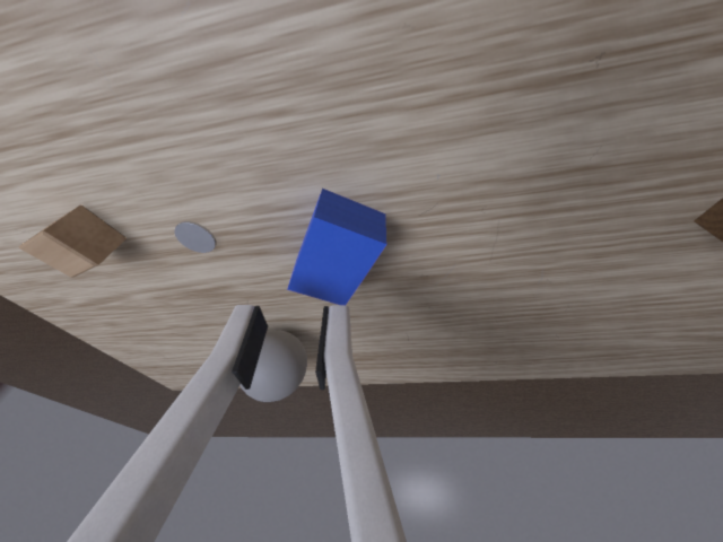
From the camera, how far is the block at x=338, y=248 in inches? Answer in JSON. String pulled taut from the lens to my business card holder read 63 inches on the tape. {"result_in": 5.2}
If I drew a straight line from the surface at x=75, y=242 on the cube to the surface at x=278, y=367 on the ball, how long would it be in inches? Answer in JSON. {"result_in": 5.5}
